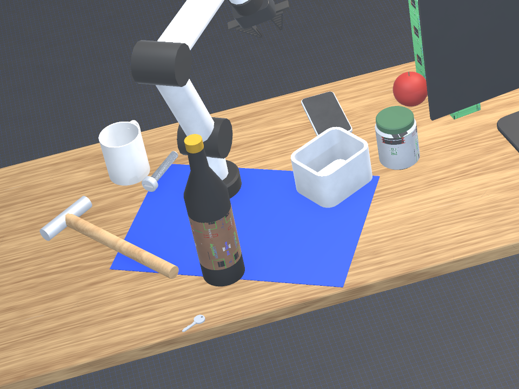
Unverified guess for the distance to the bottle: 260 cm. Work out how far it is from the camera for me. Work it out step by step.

True size: about 7.4 cm
Edges: (188, 215), (231, 204)
Size in pixels = sqrt((231 - 188)^2 + (215 - 204)^2) = 44 px
Focal length: about 1550 px
Distance from the camera = focal length * true size / size in pixels = 1550 * 7.4 / 44 = 260.7 cm
